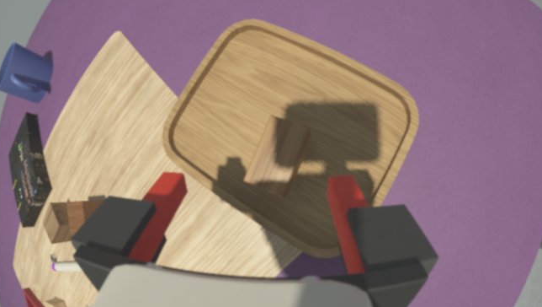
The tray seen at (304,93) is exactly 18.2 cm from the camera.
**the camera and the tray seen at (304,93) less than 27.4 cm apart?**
yes

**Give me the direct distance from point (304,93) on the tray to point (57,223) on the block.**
30.6 cm

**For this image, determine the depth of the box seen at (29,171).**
22.5 cm

